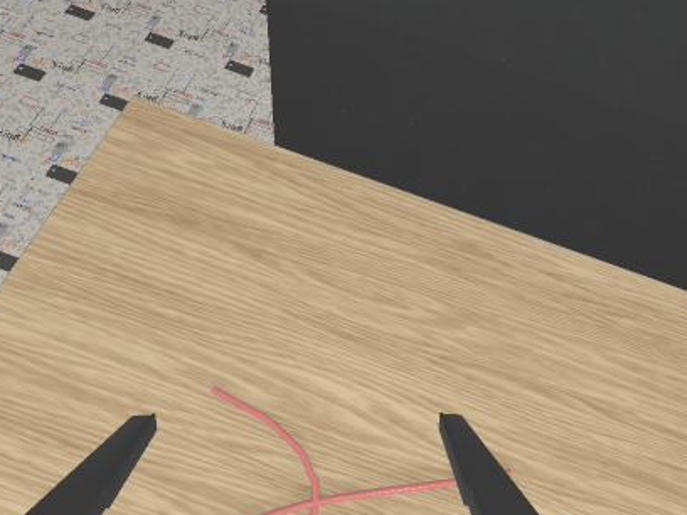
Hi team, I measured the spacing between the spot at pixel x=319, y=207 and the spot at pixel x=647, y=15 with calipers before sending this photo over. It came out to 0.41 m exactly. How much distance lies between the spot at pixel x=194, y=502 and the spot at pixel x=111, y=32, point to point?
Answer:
I get 1.335 m.
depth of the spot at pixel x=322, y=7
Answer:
That's 0.621 m.
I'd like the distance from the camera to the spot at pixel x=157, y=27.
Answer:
That's 1.303 m.
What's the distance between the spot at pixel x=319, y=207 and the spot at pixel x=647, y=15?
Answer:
Straight line: 0.41 m.
